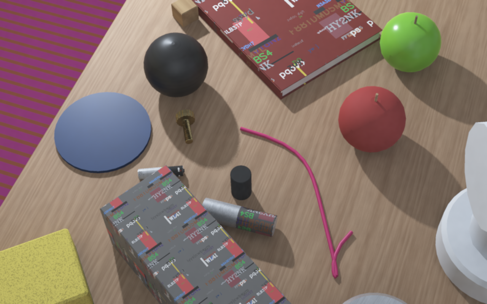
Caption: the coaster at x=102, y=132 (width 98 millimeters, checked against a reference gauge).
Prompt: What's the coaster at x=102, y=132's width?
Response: 98 millimeters

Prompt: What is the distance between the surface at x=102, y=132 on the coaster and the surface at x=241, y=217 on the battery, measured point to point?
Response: ~180 millimeters

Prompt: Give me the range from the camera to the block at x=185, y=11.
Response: ~862 millimeters

